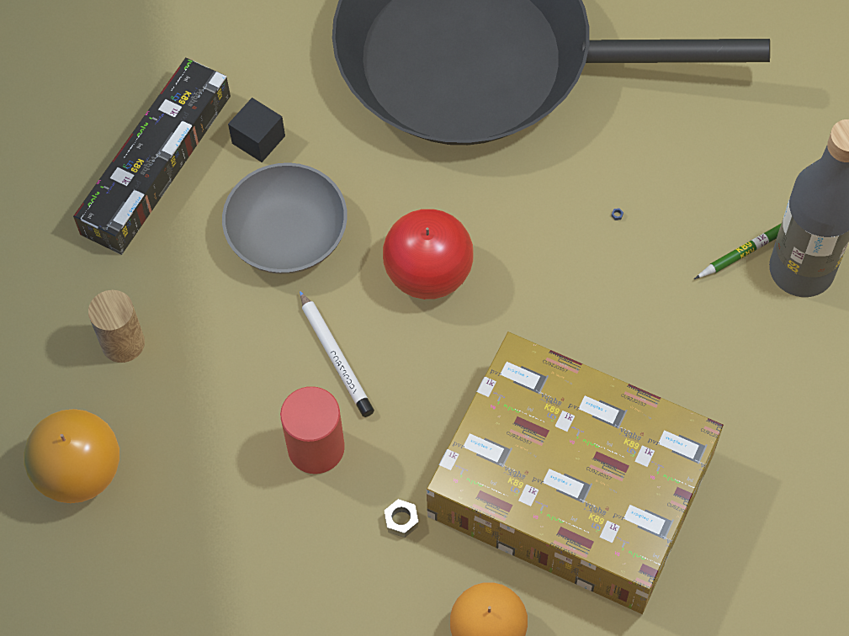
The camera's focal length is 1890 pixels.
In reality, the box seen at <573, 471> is 0.2 metres wide.
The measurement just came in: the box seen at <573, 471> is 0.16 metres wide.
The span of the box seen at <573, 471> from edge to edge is 0.16 metres.
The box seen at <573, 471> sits 1.24 metres from the camera.
